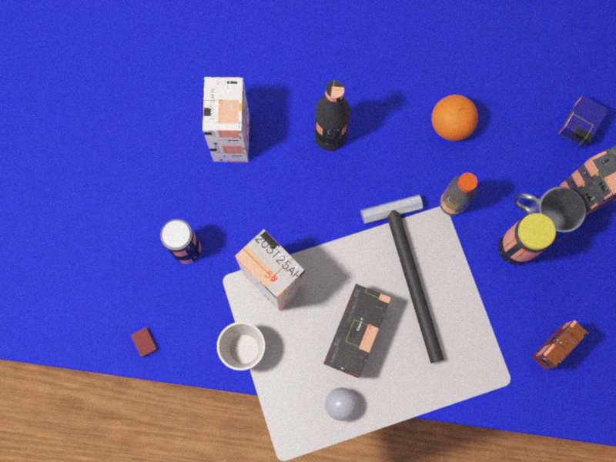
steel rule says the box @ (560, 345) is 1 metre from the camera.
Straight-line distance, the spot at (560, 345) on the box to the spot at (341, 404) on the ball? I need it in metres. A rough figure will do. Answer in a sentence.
A straight line from the spot at (560, 345) on the box to the spot at (341, 404) on the ball would be 0.3 metres long.
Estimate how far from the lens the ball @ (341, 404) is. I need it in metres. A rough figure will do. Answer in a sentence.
Measured from the camera, the ball @ (341, 404) is 1 metre away.
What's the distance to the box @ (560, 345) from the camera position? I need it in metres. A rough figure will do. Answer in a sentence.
The box @ (560, 345) sits 1 metre from the camera.
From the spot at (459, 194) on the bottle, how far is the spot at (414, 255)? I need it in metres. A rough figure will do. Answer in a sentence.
Taking depth into account, the spot at (459, 194) on the bottle and the spot at (414, 255) are 0.1 metres apart.
